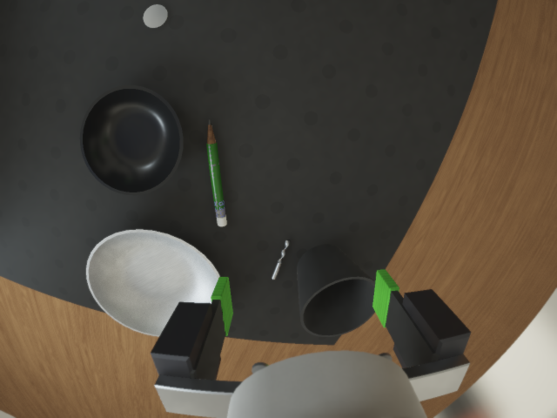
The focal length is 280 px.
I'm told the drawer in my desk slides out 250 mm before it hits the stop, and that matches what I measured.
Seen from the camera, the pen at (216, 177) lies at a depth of 266 mm.
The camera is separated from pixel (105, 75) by 210 mm.
